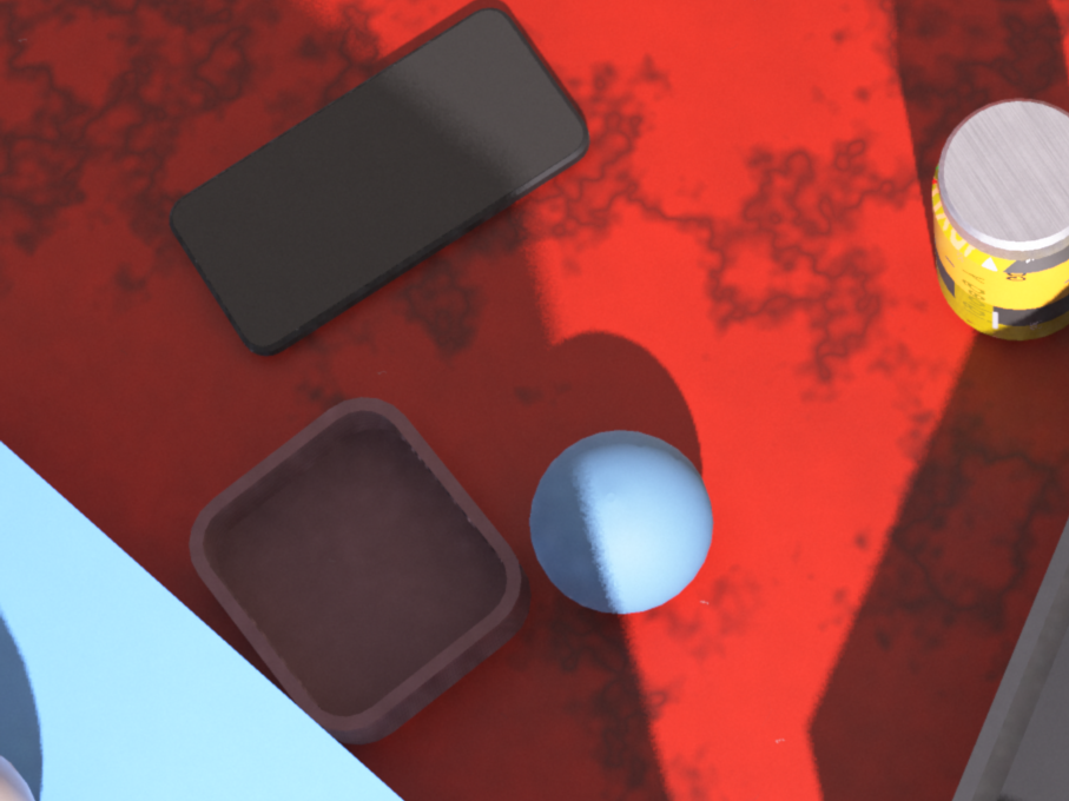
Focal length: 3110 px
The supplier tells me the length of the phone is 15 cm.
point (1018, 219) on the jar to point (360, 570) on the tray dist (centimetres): 27
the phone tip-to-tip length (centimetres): 15
